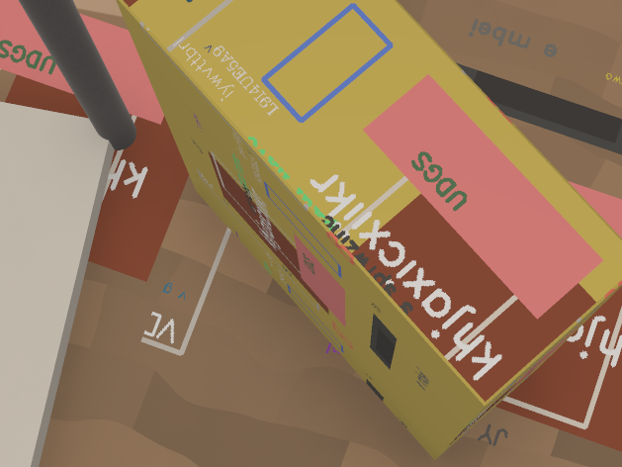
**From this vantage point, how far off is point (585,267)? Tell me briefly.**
Depth: 368 millimetres.

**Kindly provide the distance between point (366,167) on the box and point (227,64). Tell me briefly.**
Around 49 millimetres, point to point.

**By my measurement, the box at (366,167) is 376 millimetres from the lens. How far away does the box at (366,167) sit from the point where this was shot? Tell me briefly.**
According to the information above, 376 millimetres.

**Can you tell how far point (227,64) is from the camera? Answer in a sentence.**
The camera is 384 millimetres from point (227,64).

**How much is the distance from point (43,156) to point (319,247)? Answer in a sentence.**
It comes to 222 millimetres.

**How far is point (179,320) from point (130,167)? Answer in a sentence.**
I get 73 millimetres.

